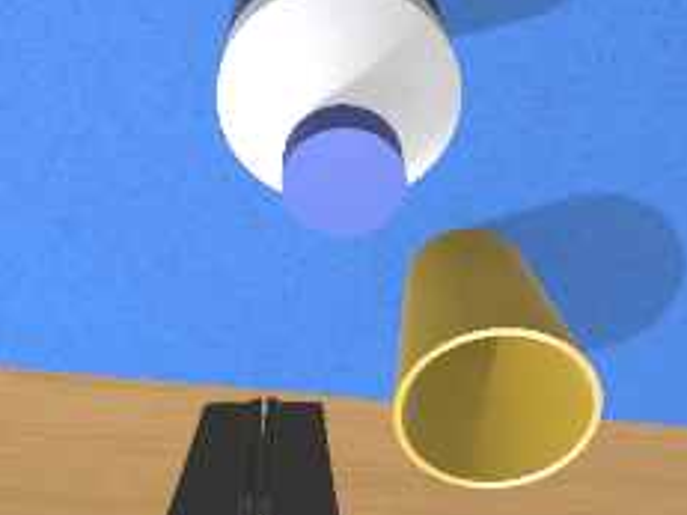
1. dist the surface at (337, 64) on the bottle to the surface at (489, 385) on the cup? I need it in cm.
Just about 22 cm.
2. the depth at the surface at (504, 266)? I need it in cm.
Estimated at 39.4 cm.
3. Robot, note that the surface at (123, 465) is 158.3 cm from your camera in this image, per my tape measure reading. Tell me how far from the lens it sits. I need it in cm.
The camera is 158.3 cm from the surface at (123, 465).
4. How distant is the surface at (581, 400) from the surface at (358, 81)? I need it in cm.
19.3 cm
